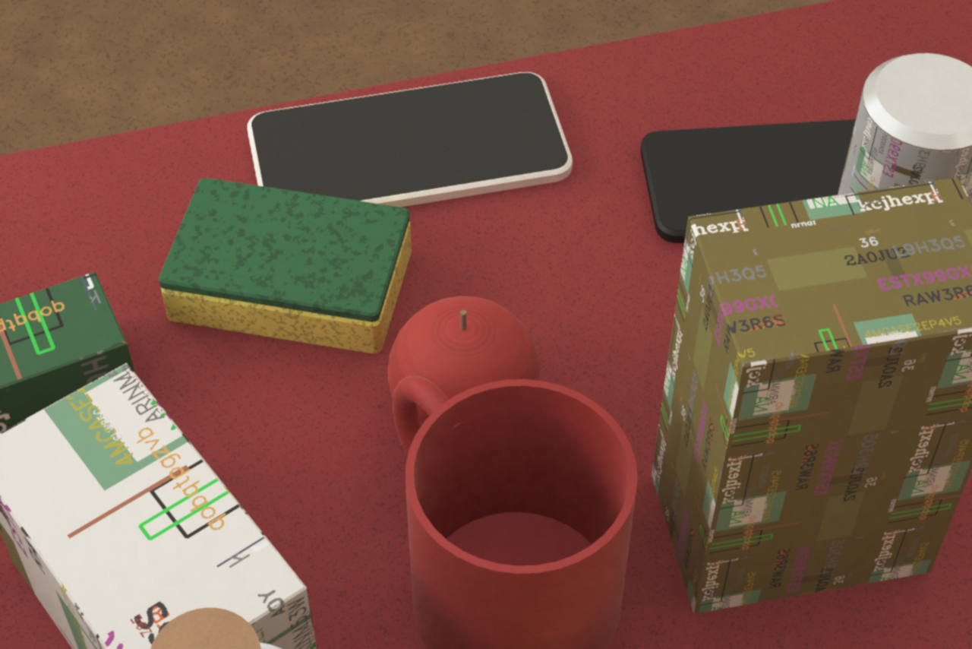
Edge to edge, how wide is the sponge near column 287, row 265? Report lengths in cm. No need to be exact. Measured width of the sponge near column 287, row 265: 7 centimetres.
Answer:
7 centimetres
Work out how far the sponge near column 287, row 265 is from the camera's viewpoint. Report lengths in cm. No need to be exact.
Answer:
76 centimetres
